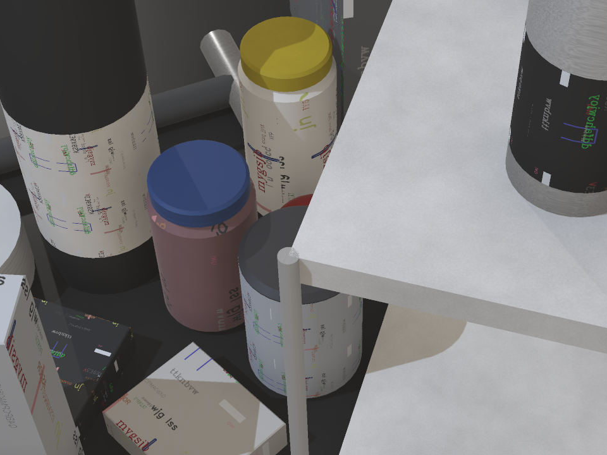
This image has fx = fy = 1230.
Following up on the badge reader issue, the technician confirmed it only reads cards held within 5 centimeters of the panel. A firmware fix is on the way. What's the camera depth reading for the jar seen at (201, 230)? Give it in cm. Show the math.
Actual size ≈ 6.0 cm
Edge pixels: (154, 245), (248, 228)
Apparent size = √((248 − 154)² + (245 − 228)²) = 96 px
Depth = focal length × actual size ÷ apparent size = 1230 × 6.0 ÷ 96 = 76.9 cm
